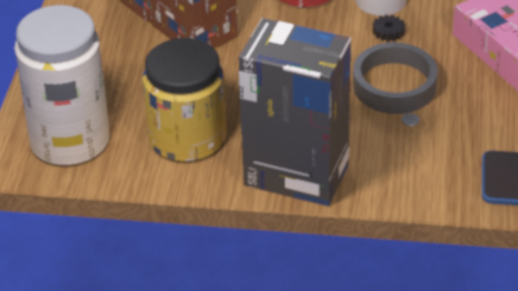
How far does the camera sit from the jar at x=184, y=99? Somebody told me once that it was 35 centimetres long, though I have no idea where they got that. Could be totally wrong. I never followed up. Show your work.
Real size ~ 12.6 cm
Endpoints: (179, 38), (190, 160)
Apparent size = sqrt((190 - 179)**2 + (160 - 38)**2) = 122 px
Focal length ~ 1540 px
Depth = focal length * real size / apparent size = 1540 * 12.6 / 122 = 159.0 cm
